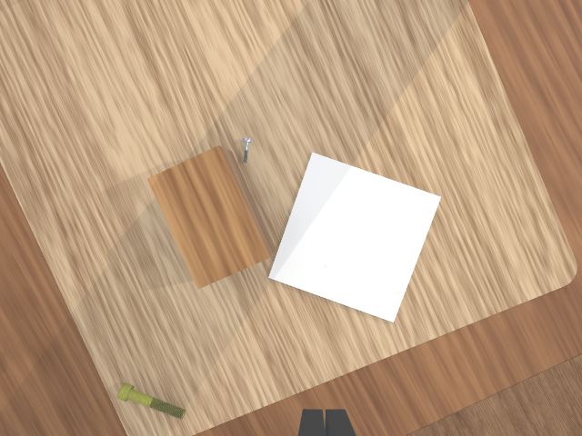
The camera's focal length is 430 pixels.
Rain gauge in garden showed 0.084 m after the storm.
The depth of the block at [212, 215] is 0.28 m.
